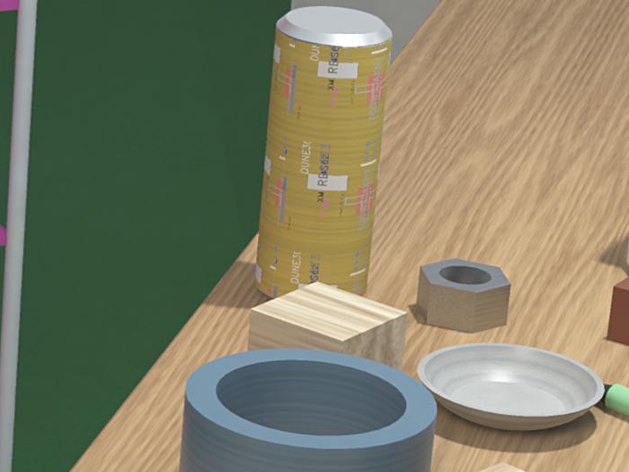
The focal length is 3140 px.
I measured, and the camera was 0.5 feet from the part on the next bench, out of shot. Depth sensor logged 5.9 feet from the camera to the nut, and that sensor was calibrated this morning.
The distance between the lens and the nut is 5.9 feet.
